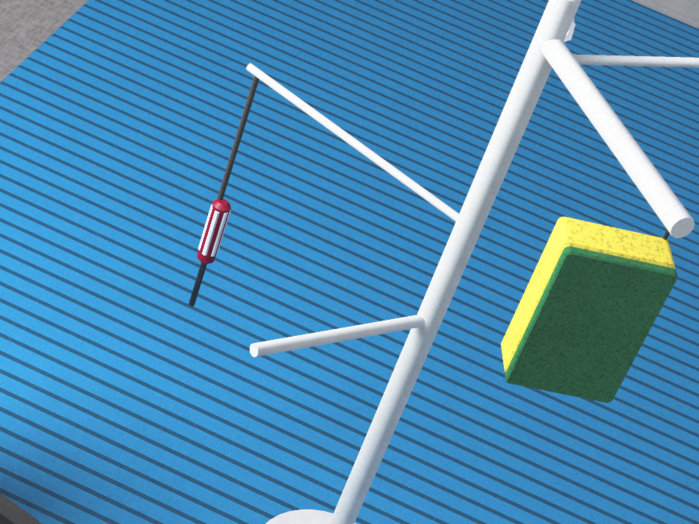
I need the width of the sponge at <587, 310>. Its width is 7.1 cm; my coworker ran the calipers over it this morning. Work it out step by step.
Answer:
Real size = 7.1 cm (your figure)
Answer: 7.1 cm
